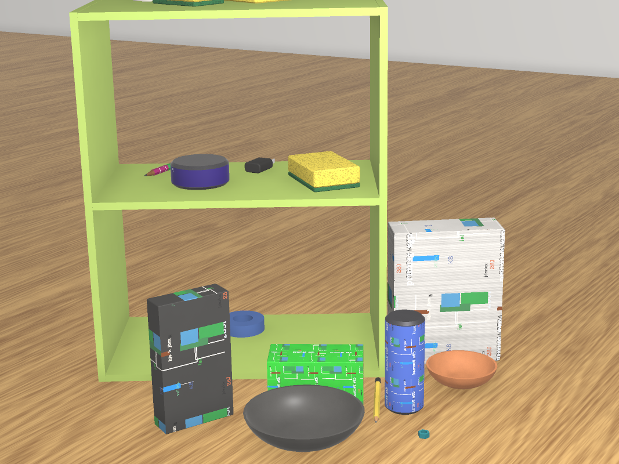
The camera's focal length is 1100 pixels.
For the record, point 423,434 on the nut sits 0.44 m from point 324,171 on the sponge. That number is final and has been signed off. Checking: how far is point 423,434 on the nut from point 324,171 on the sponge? 0.44 m
